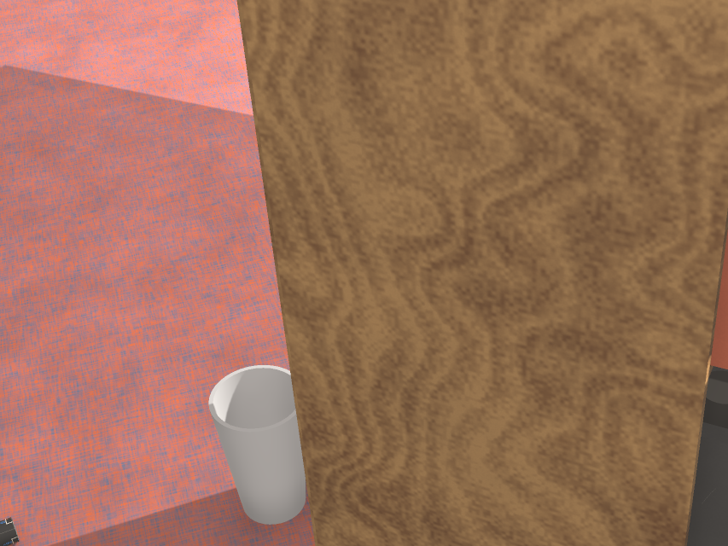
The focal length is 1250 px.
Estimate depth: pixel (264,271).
Pixel (264,271) has a depth from the camera of 112.1 centimeters.
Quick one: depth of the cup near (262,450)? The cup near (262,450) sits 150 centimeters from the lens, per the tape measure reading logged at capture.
The range from the camera to the cup near (262,450) is 150 centimeters.
